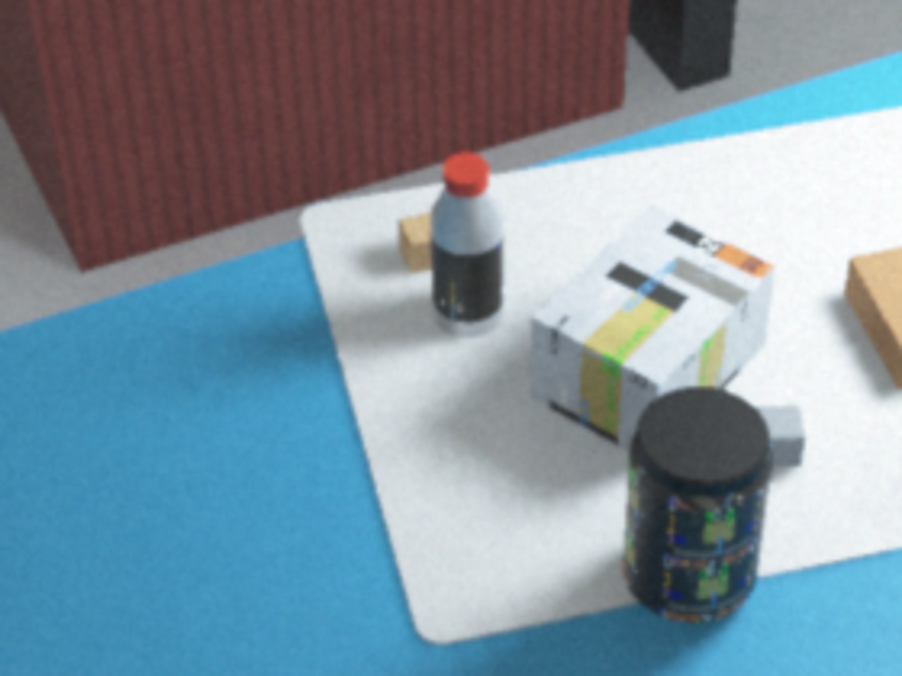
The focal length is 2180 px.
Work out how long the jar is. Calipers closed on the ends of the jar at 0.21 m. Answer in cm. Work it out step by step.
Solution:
Actual size ≈ 21.0 cm (given)
So the length is 21.0 cm.
